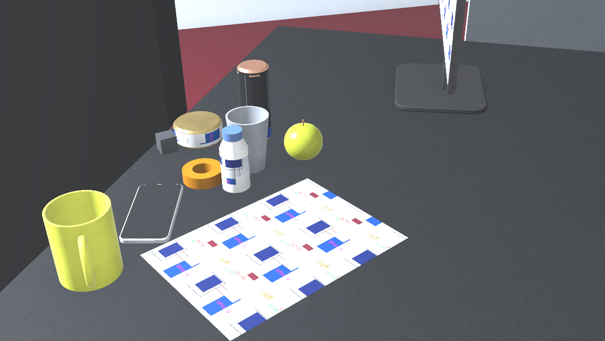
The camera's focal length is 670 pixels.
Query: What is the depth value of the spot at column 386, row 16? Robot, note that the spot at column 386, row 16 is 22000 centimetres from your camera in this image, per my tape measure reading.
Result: That 22000 centimetres doesn't fit this picture. I'd estimate 399.6 centimetres.
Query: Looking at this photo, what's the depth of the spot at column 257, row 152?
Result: That's 105.5 centimetres.
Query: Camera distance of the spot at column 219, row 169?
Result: About 105 centimetres.
